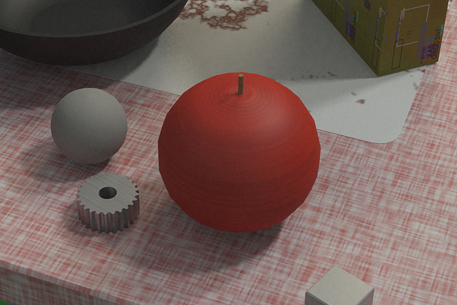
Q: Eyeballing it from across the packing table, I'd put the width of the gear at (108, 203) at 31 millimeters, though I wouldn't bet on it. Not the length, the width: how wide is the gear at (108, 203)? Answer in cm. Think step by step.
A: Distance from the camera ≈ 51.9 cm
Edges: (77, 206), (139, 199)
Size in the image = √((139 − 77)² + (206 − 199)²) = 62 px
Focal length ≈ 1050 px
Real size = distance from the camera × size in the image ÷ focal length = 51.9 × 62 ÷ 1050 = 3.1 cm
